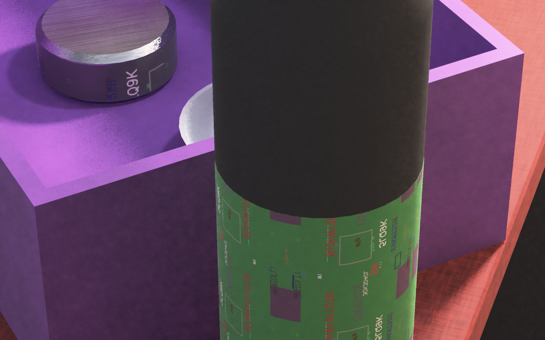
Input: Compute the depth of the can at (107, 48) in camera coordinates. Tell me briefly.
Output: It's about 99.2 cm away.
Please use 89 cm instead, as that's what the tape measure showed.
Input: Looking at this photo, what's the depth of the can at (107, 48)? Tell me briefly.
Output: The answer is 89 cm.
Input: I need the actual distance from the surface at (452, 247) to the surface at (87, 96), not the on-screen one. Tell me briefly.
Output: I get 22.3 cm.
